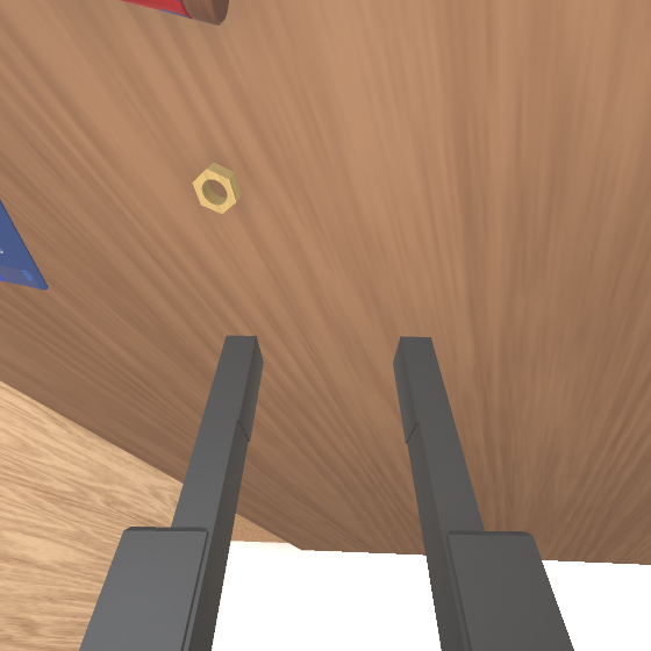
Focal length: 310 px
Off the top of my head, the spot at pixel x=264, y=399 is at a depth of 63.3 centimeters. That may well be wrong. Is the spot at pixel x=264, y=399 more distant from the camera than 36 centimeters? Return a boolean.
False
